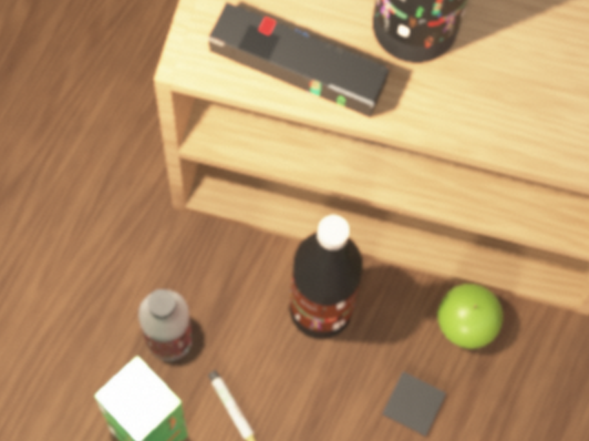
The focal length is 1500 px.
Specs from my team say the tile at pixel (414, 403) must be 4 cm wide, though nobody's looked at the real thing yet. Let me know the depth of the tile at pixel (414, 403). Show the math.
Real span ~ 5.5 cm
Opposite edges: (392, 392), (434, 413)
Span in the image = sqrt((434 - 392)**2 + (413 - 392)**2) = 47 px
Depth = focal length * real span / span in the image = 1500 * 5.5 / 47 = 175.5 cm
